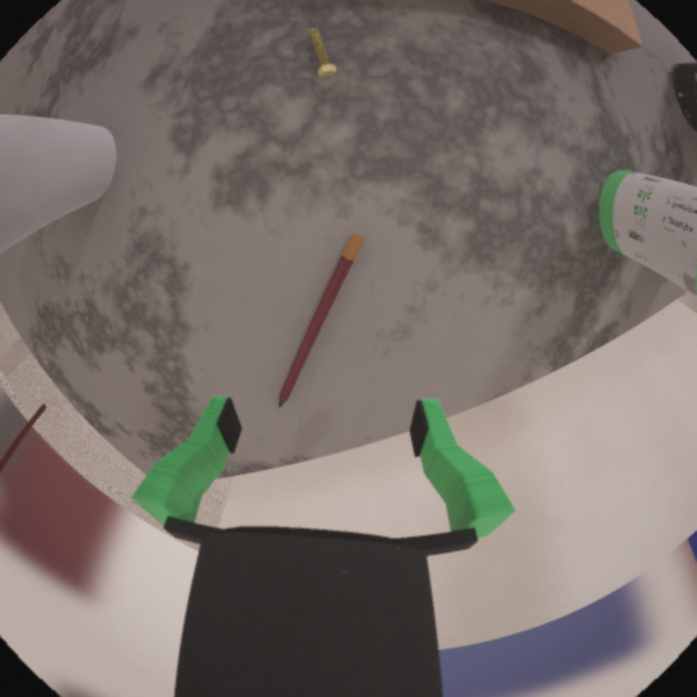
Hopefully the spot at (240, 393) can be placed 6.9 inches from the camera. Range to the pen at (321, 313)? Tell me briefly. Maybe 6.7 inches.
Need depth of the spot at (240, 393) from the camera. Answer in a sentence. It's 8.7 inches away.
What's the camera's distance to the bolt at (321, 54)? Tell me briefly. Approximately 3.4 inches.
